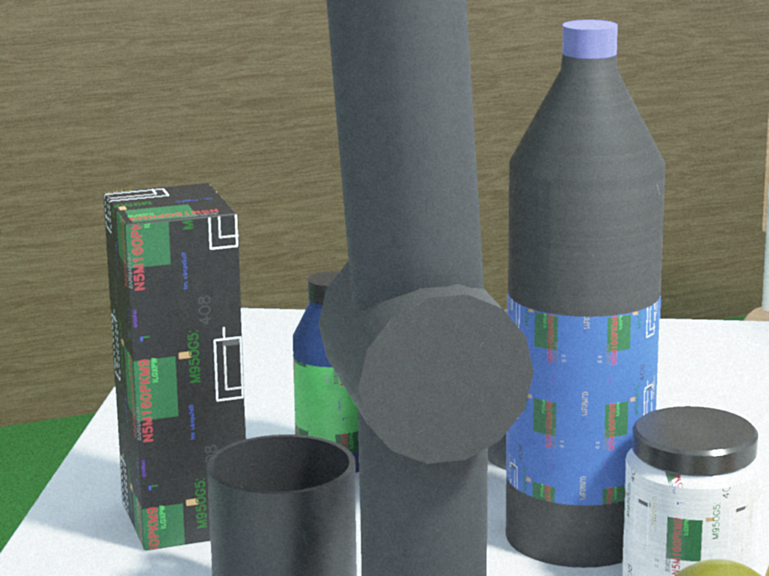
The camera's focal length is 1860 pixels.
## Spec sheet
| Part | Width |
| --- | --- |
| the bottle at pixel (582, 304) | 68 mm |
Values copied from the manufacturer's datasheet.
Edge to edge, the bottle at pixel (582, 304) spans 68 mm.
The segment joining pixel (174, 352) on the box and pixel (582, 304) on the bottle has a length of 188 mm.
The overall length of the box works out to 169 mm.
